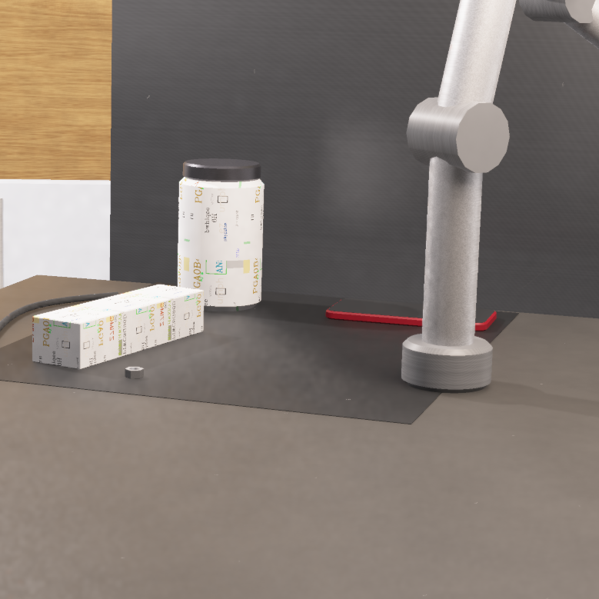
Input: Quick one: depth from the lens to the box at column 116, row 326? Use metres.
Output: 1.38 meters or so.
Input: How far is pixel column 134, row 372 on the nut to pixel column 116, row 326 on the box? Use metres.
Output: Roughly 0.08 meters.
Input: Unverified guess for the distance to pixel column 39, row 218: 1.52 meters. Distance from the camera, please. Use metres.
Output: I'd say 2.82 meters.
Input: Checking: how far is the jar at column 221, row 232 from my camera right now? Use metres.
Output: It's 1.58 meters away.
